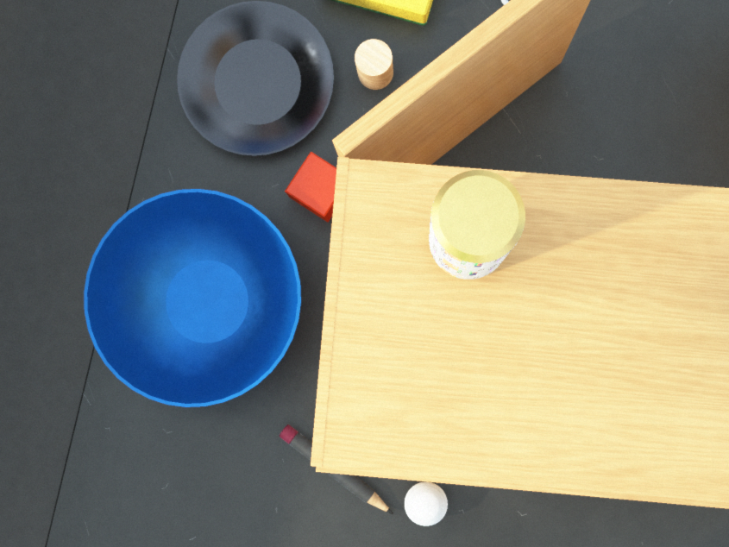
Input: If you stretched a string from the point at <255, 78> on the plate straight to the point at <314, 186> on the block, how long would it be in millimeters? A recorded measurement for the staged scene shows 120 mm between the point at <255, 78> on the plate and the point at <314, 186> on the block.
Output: 120 mm
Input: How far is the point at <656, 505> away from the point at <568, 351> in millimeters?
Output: about 333 mm
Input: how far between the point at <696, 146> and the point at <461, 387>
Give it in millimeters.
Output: about 410 mm
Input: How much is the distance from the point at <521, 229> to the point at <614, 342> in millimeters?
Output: about 144 mm
